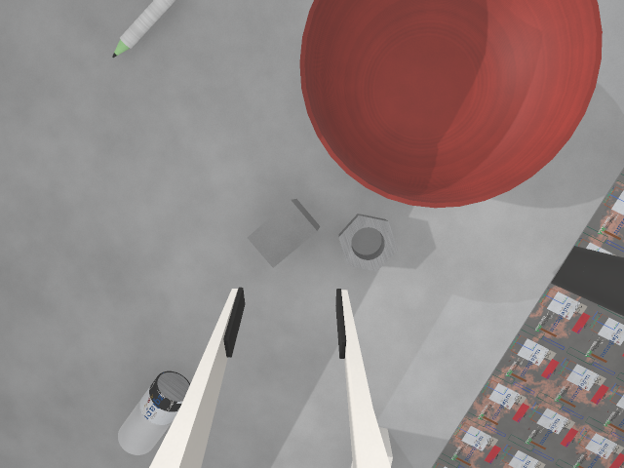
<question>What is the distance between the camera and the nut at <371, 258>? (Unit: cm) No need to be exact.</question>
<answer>About 26 cm.</answer>
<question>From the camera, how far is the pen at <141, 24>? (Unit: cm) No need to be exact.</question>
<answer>About 26 cm.</answer>
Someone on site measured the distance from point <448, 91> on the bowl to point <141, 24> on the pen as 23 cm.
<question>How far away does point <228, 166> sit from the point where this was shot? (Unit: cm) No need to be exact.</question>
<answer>About 27 cm.</answer>
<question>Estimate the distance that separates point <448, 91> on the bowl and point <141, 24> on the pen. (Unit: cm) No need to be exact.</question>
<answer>23 cm.</answer>
